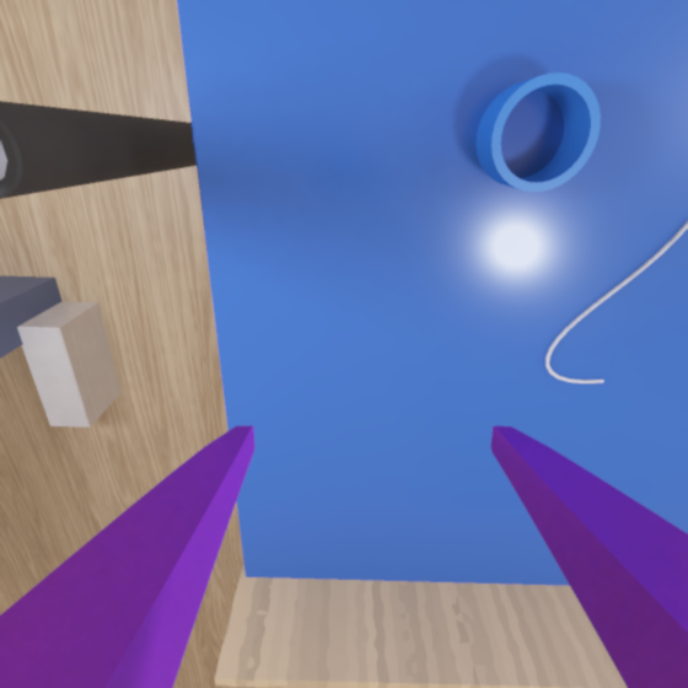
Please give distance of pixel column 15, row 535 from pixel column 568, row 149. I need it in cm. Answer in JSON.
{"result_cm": 241}
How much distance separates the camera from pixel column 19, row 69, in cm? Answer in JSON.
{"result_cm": 102.8}
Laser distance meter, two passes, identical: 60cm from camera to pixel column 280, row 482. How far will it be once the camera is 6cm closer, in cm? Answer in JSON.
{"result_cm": 54}
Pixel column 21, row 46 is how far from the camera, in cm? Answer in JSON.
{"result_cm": 100.5}
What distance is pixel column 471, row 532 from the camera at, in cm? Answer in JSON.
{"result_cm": 64.5}
